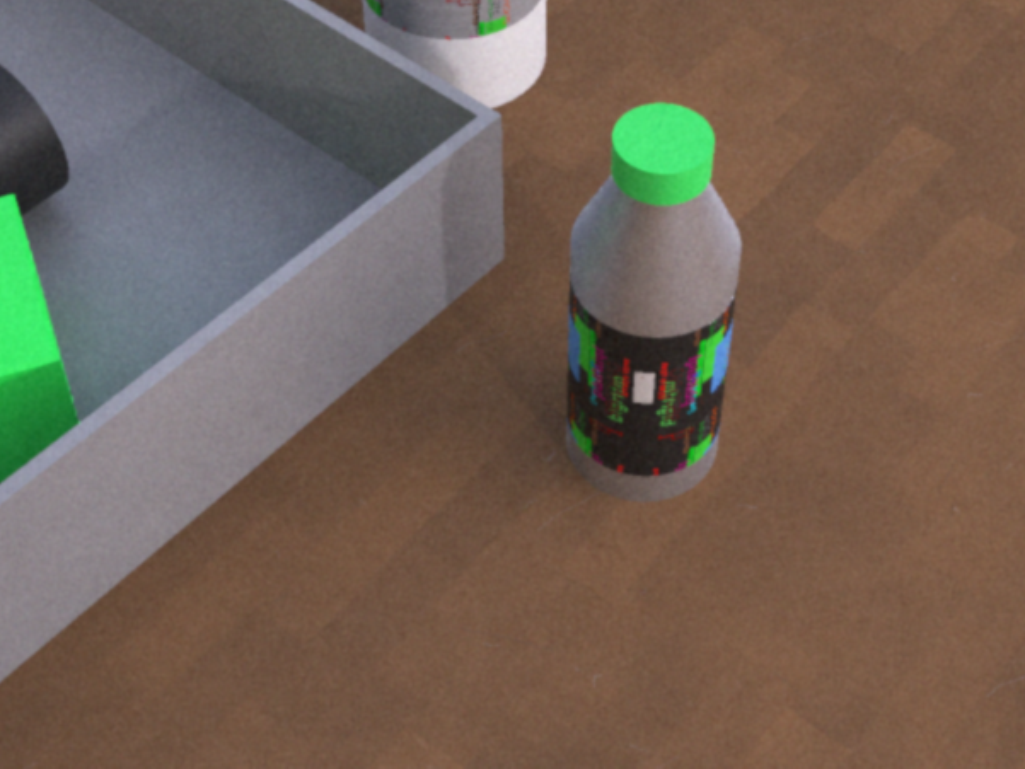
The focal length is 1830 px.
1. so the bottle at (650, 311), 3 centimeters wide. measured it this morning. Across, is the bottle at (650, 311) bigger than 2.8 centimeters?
Yes
